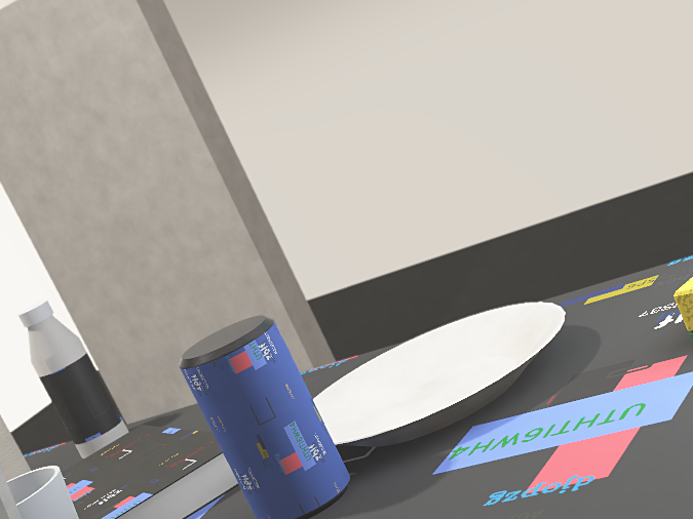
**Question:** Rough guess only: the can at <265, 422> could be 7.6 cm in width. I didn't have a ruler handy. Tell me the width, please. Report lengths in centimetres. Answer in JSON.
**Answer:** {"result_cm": 6.5}

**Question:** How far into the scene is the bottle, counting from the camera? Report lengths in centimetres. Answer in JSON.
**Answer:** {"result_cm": 136.5}

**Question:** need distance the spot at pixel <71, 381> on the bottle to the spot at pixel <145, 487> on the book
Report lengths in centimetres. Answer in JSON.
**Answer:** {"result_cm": 30.9}

